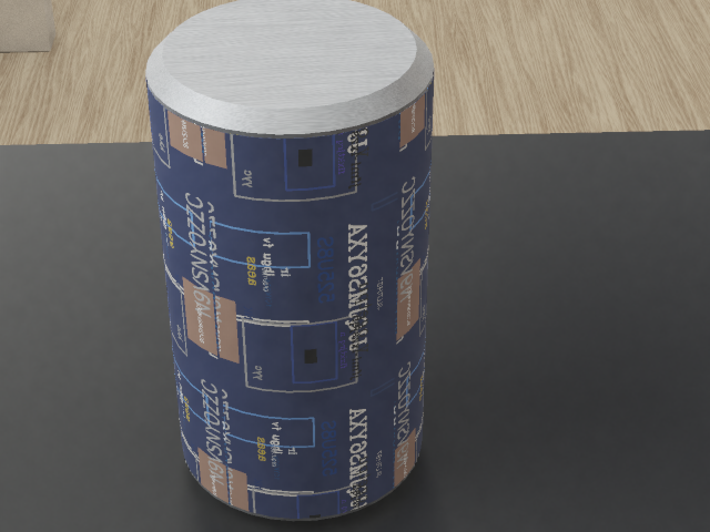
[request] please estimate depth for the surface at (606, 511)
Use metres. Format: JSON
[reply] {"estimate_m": 0.371}
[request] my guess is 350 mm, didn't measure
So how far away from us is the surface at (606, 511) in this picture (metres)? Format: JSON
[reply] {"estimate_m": 0.371}
